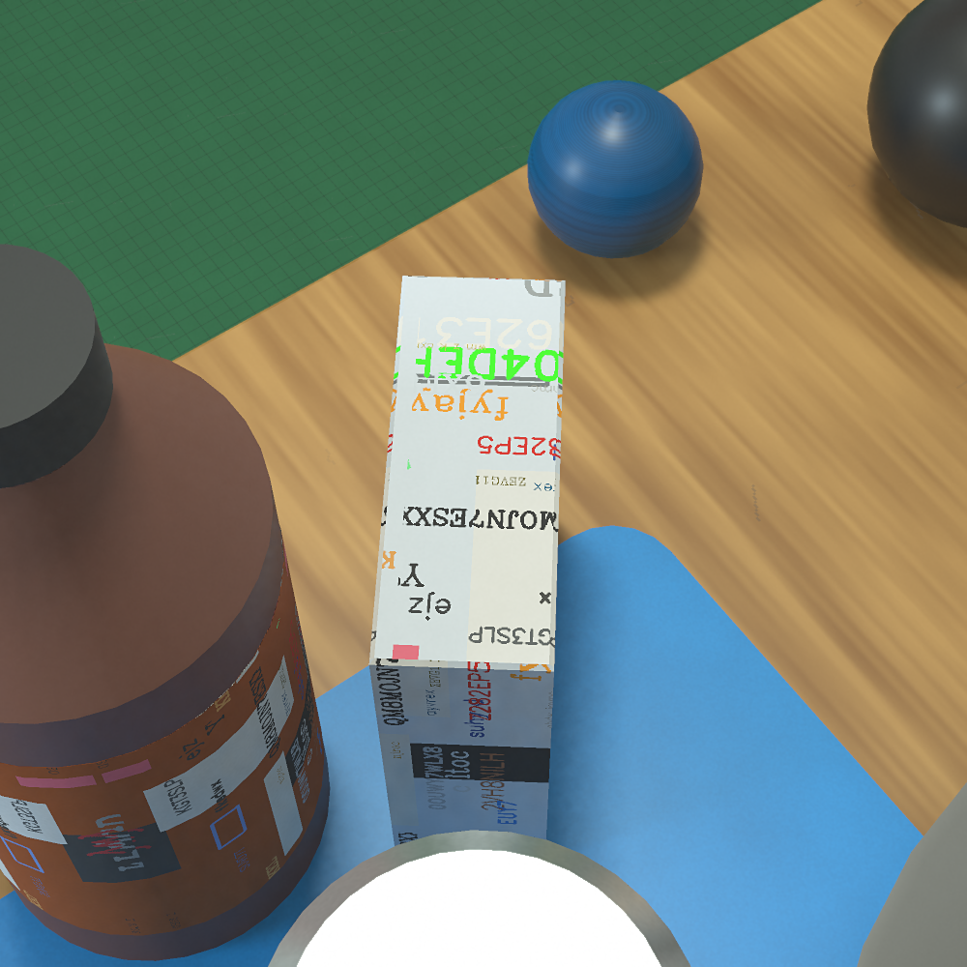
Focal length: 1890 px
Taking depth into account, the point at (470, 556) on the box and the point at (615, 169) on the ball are 13.5 cm apart.
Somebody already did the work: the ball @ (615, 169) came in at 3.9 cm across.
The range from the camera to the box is 30.5 cm.
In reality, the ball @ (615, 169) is 3.9 cm wide.
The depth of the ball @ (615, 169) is 41.1 cm.
